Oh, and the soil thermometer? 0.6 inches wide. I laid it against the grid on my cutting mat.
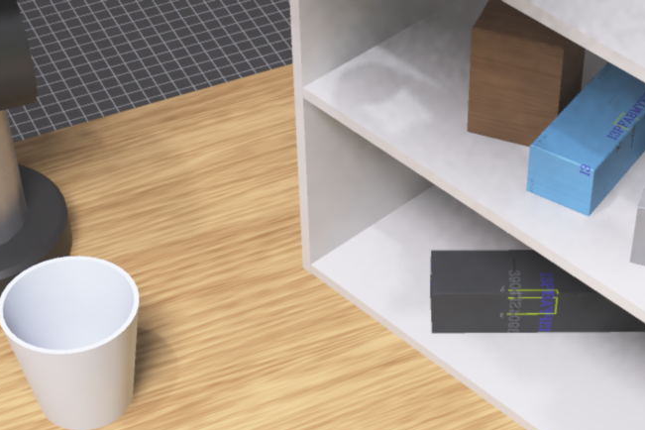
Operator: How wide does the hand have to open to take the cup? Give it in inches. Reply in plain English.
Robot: Around 3.2 inches, I'd say.
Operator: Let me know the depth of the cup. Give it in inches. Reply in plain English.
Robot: The camera is 45.6 inches from the cup.
